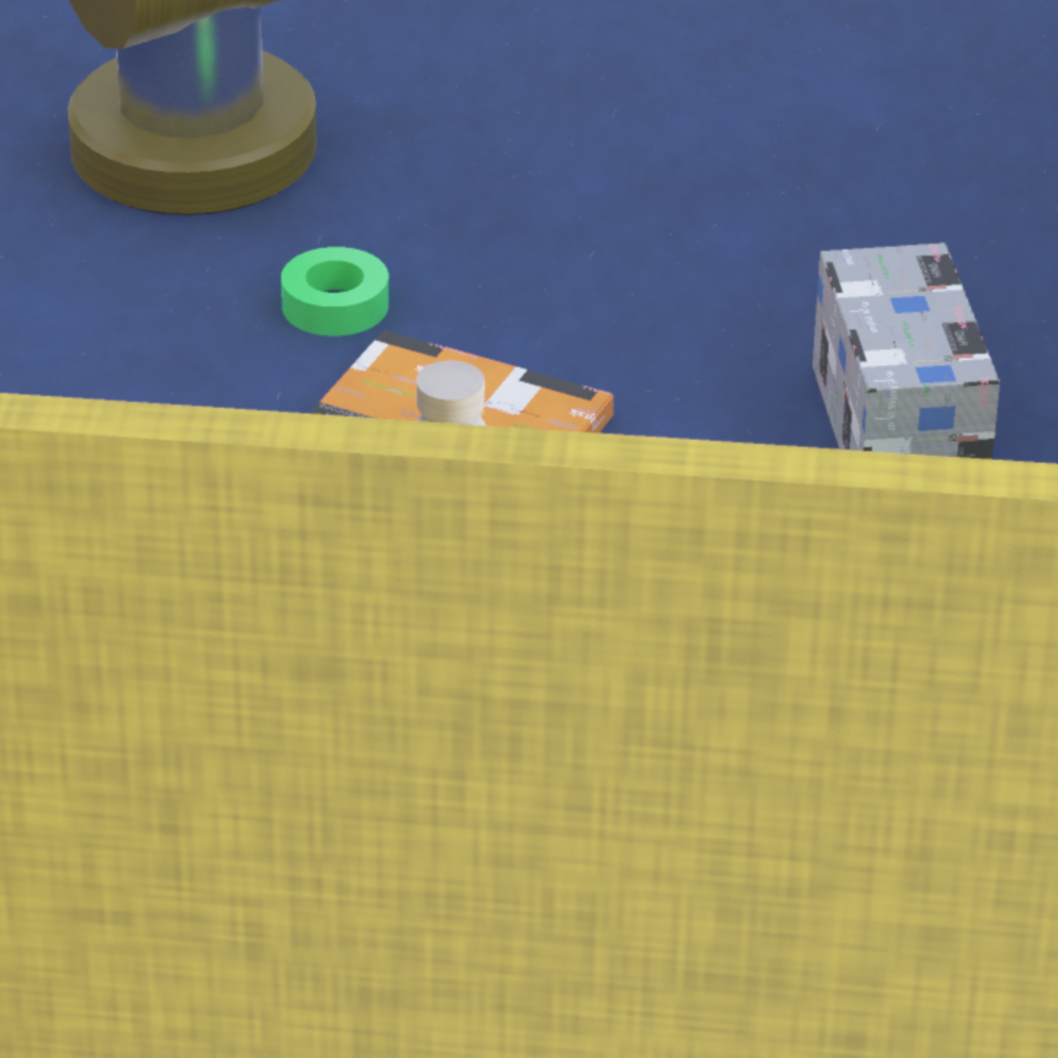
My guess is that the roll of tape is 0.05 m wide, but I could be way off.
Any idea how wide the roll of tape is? 0.06 m
